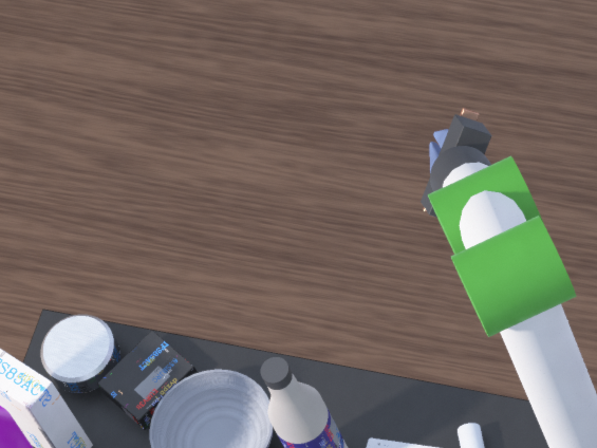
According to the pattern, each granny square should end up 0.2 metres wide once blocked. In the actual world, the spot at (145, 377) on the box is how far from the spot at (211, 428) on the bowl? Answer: About 0.1 metres.
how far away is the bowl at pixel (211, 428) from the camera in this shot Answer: Estimated at 4.33 metres.
